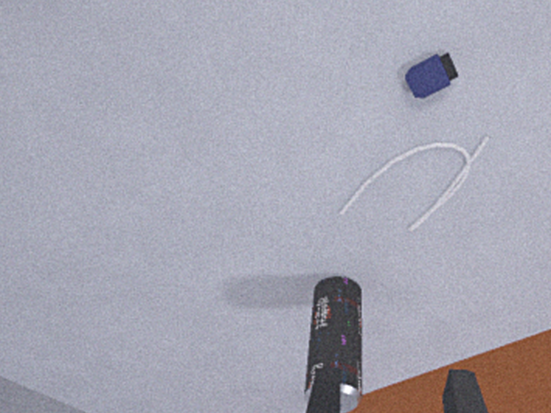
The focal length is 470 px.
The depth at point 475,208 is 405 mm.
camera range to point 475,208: 405 mm
